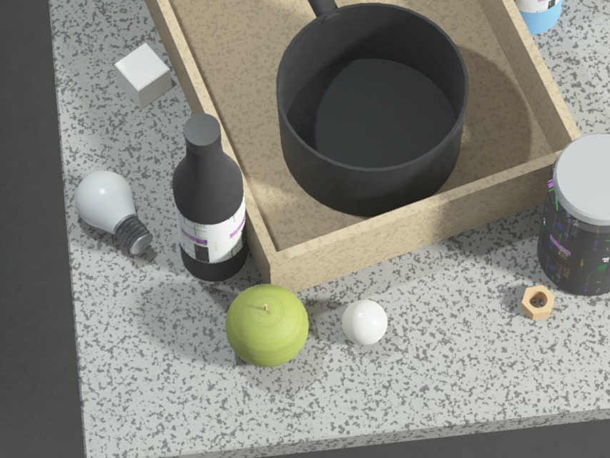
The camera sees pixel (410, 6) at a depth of 2.33 metres.
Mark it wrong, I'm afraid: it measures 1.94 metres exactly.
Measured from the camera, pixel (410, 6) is 1.94 metres away.
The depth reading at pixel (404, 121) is 1.89 metres.
